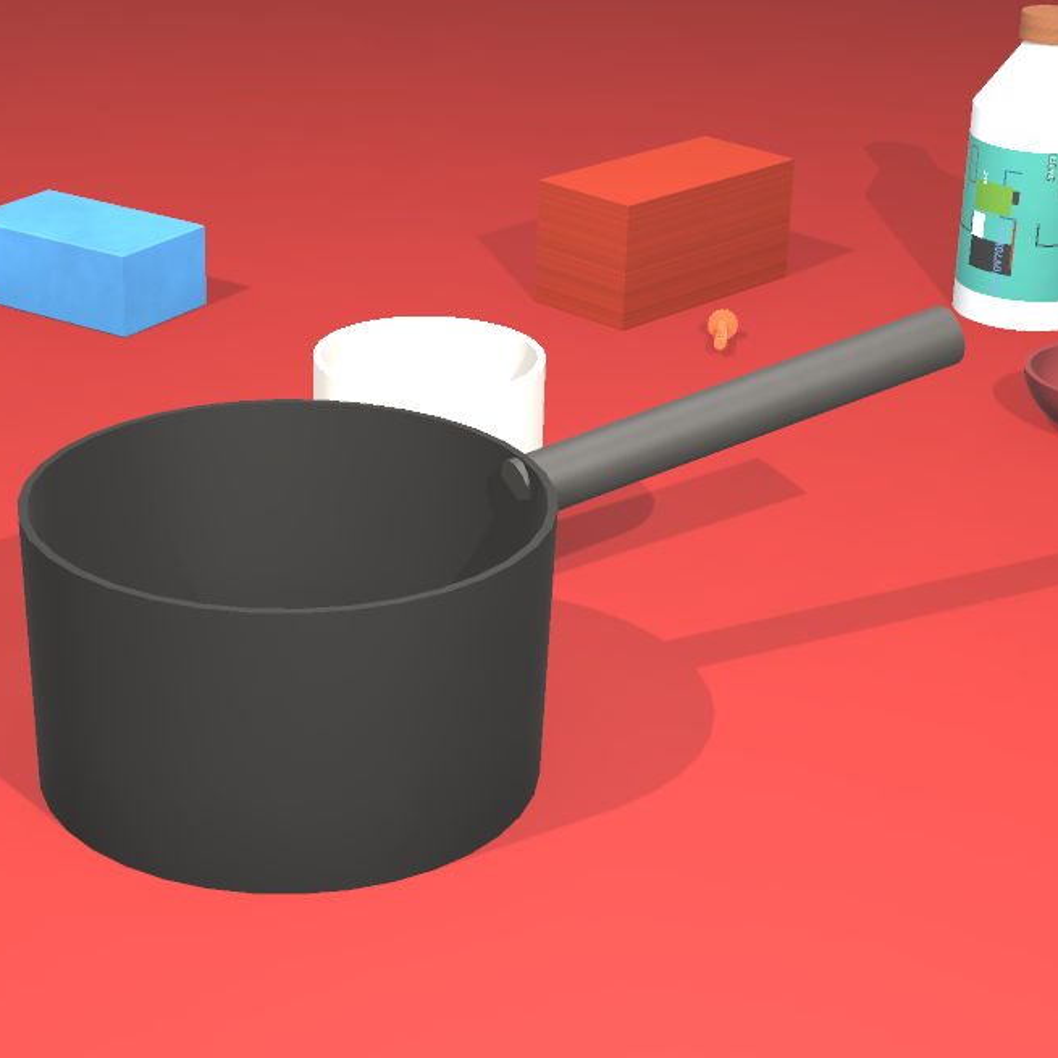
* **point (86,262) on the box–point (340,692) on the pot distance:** 52.2 cm.
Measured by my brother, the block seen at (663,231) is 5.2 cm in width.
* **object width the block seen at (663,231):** 5.2 cm.
